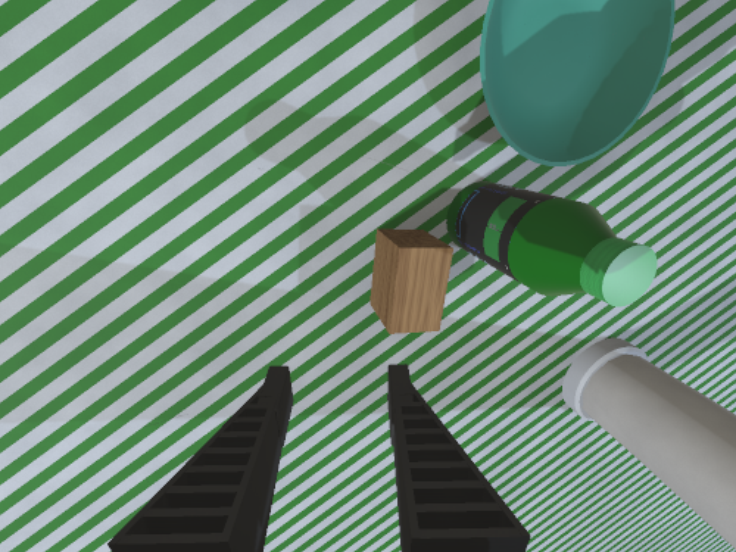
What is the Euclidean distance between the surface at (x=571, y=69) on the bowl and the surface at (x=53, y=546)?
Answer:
around 52.7 cm
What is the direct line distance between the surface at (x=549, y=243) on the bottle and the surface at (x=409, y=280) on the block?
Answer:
around 8.2 cm
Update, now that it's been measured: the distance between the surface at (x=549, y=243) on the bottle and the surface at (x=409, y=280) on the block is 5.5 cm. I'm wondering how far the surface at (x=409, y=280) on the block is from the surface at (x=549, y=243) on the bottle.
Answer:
5.5 cm
